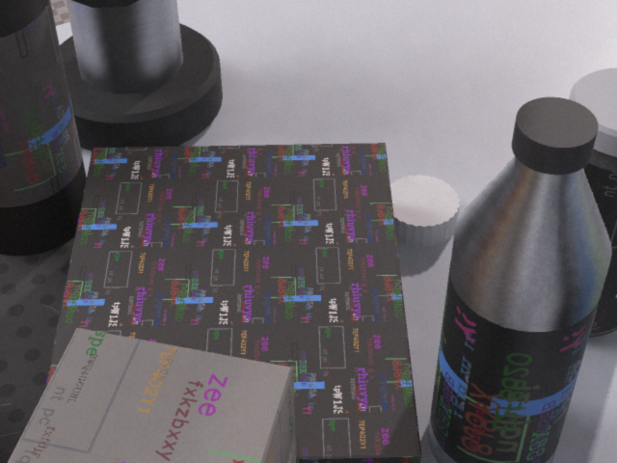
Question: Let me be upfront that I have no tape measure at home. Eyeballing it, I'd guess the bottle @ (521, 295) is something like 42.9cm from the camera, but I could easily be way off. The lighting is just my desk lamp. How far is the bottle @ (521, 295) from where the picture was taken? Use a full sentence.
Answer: Along the camera's viewing axis, the bottle @ (521, 295) is 40.4cm out.

